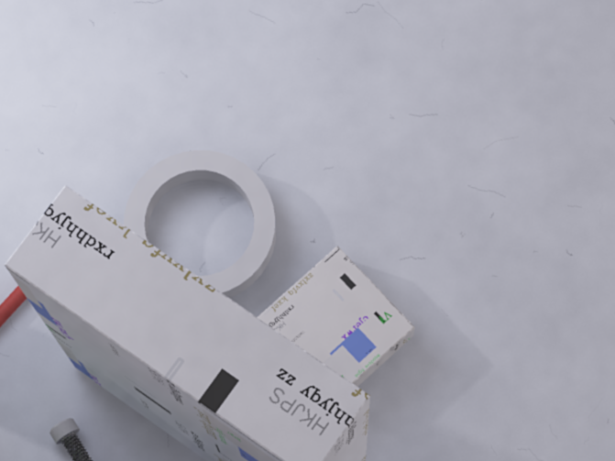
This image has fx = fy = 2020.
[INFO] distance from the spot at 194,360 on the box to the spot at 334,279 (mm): 303
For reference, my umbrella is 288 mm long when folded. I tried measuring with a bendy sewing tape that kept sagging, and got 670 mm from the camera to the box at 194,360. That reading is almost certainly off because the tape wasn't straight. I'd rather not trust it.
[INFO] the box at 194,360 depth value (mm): 1085
